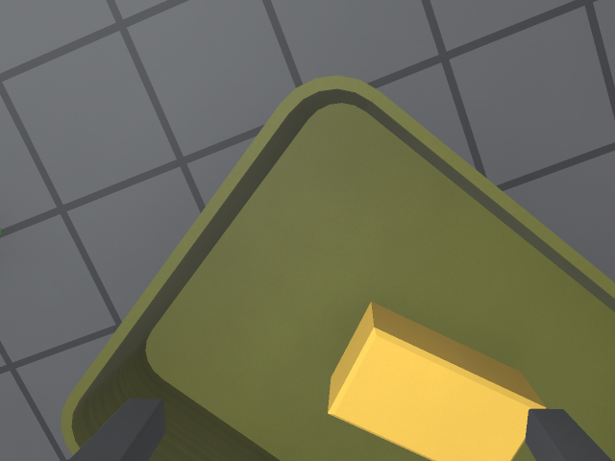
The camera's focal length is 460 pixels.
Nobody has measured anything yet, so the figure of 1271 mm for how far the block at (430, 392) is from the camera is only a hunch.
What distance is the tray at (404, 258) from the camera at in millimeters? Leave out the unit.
144
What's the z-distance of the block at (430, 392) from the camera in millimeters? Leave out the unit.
127
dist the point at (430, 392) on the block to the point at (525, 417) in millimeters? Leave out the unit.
28
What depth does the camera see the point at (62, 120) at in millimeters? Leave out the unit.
149
